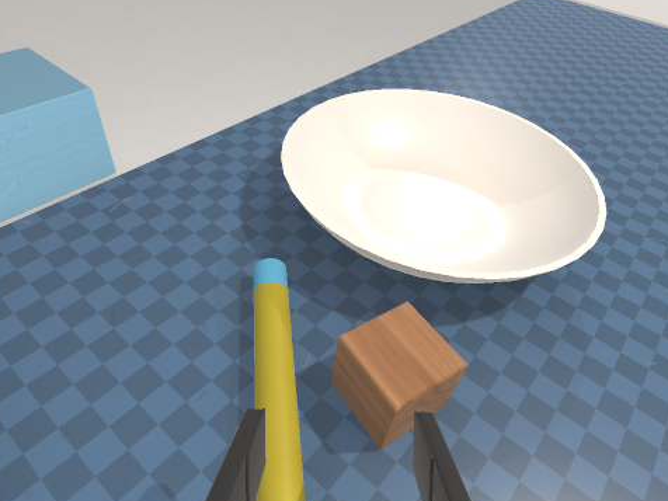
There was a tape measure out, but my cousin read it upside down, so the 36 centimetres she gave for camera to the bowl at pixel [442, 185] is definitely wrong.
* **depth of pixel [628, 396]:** 18 centimetres
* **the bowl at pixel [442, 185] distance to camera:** 26 centimetres
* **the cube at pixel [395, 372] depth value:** 14 centimetres
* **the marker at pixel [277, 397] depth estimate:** 15 centimetres
